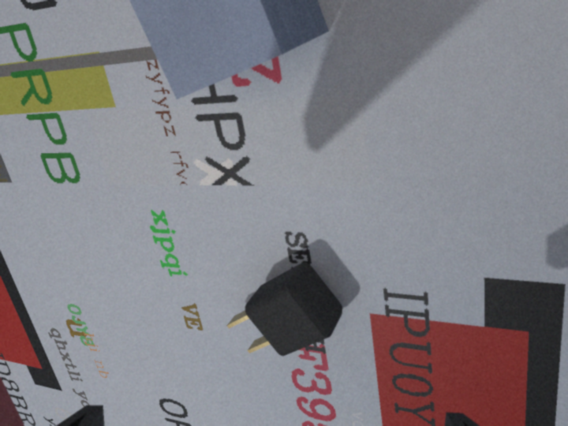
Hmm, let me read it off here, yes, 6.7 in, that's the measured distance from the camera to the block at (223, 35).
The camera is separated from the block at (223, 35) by 6.7 in.
